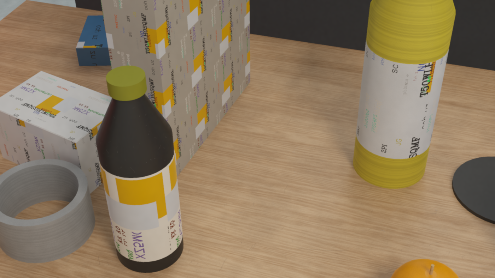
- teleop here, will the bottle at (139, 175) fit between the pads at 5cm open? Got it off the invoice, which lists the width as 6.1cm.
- no
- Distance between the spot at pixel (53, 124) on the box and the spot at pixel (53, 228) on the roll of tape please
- Straight line: 11.9cm.
